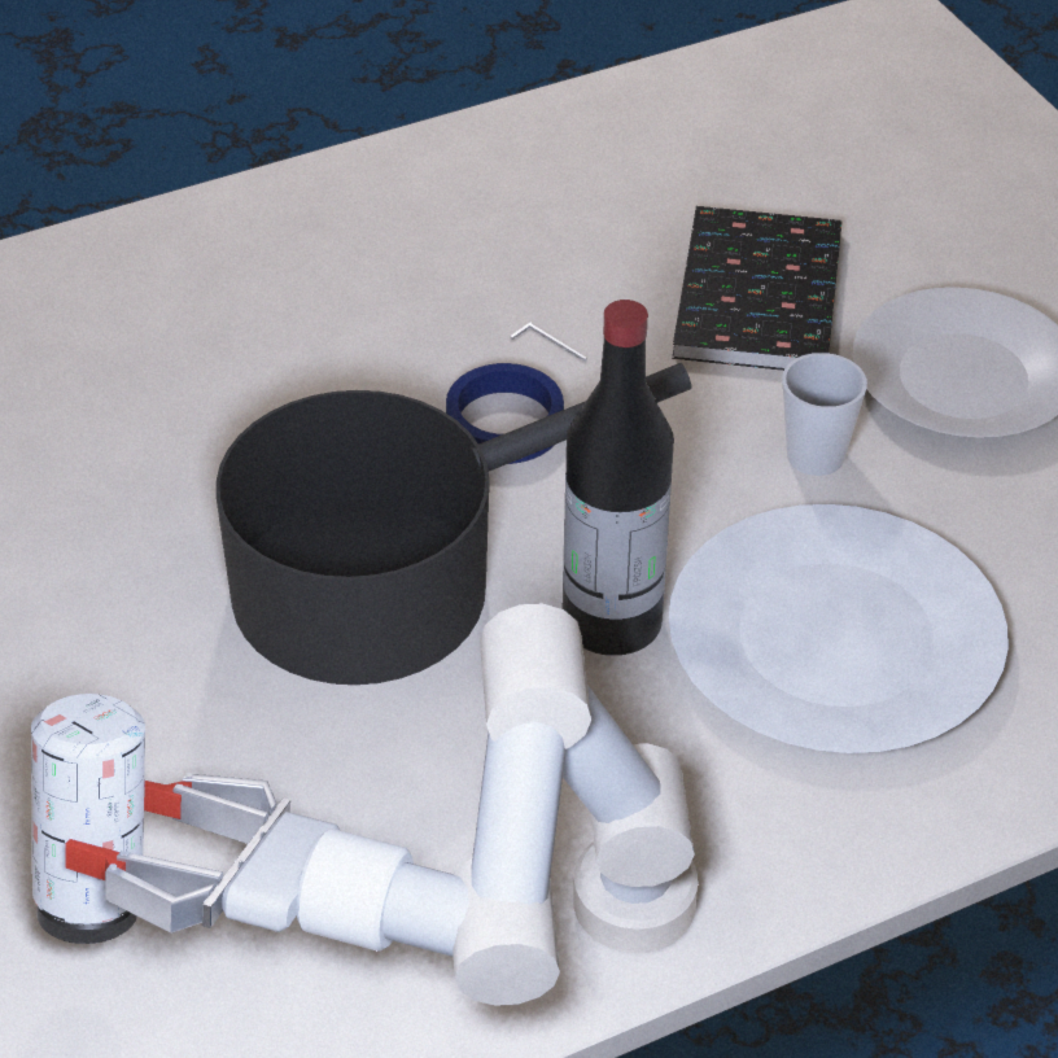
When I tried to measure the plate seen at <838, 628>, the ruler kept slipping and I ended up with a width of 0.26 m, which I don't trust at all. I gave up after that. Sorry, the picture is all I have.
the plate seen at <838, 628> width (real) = 0.25 m
